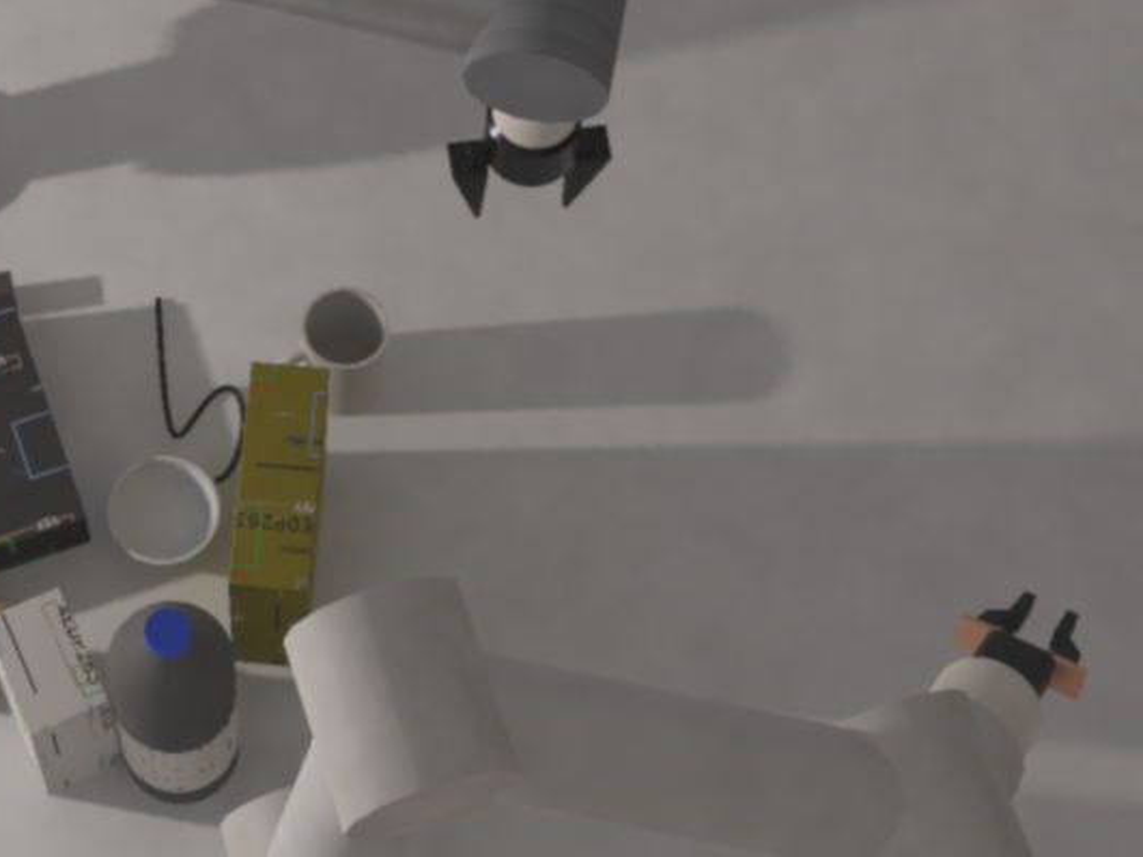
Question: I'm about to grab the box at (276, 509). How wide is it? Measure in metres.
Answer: 0.06

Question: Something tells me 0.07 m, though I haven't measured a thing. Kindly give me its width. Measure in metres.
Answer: 0.06

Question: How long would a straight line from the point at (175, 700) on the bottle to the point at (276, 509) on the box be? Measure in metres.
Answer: 0.18

